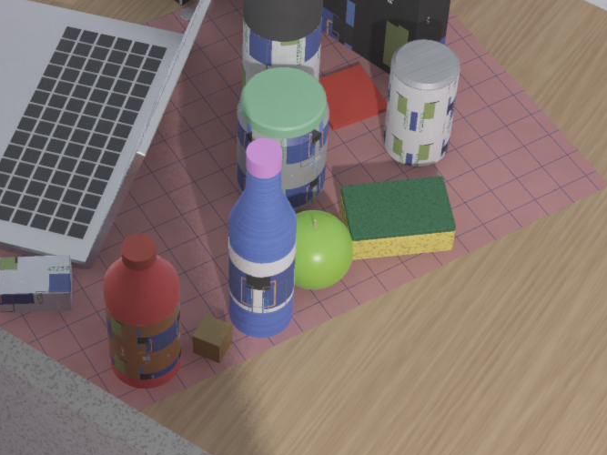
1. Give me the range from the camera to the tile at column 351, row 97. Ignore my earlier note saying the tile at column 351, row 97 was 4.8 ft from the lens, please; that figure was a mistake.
6 ft
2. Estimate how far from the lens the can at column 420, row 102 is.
5.6 ft
